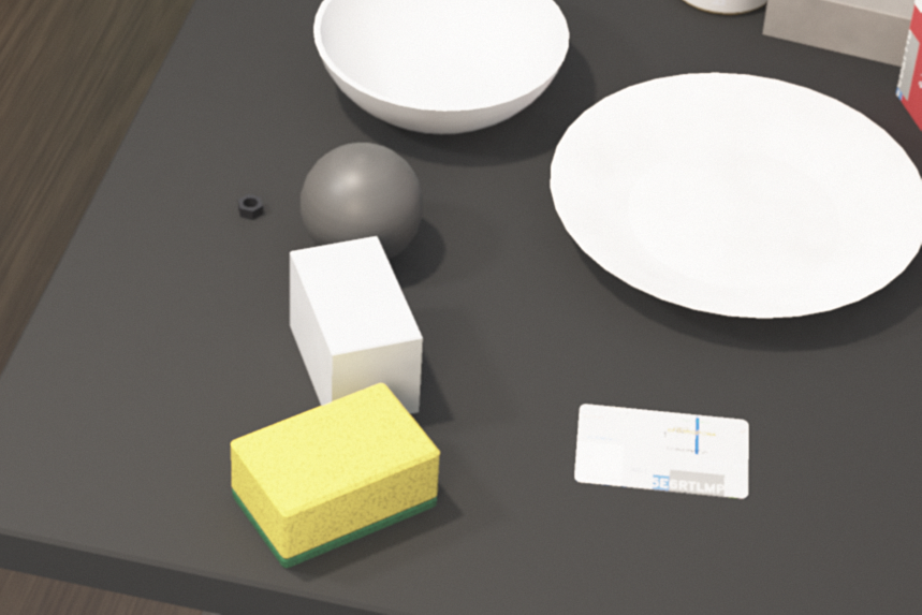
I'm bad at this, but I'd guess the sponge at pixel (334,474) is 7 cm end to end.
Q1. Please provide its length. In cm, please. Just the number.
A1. 10

